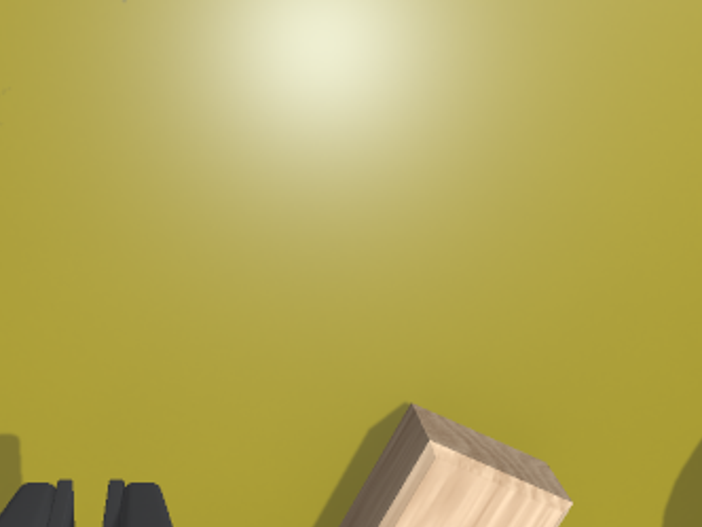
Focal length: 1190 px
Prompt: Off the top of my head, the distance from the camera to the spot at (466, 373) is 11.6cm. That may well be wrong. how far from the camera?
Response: 16cm

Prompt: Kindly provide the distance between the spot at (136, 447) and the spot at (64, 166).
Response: 3.9cm

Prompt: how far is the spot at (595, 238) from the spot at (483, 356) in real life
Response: 2.1cm

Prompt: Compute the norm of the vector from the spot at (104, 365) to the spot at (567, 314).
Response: 6.1cm

